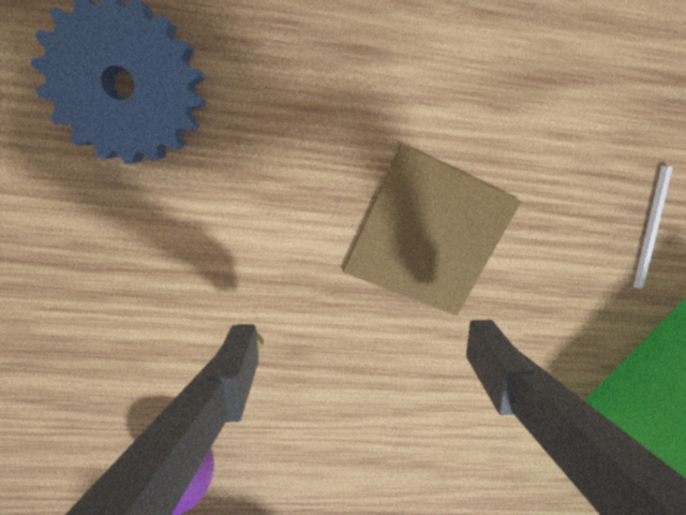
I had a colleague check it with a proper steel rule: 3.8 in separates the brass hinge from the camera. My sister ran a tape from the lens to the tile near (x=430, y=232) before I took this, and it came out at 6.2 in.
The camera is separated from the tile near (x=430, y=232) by 6.2 in.
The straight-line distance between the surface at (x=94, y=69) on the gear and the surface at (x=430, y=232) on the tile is 5.1 in.
